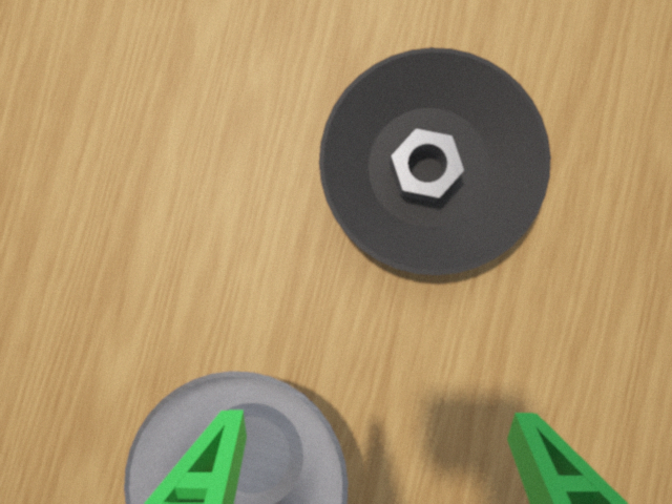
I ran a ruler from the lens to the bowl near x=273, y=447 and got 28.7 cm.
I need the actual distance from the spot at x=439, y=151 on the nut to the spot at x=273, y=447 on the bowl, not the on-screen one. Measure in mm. 210
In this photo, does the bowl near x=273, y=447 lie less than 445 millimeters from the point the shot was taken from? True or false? True
